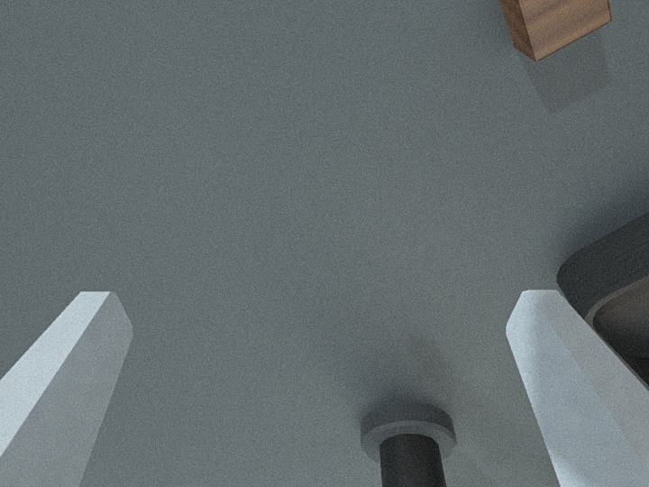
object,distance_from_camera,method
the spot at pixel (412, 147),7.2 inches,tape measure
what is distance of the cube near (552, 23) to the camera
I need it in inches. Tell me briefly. 5.1 inches from the camera.
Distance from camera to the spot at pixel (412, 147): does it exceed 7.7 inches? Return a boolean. false
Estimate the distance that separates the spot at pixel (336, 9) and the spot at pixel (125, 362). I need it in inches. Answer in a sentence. It comes to 10.8 inches.
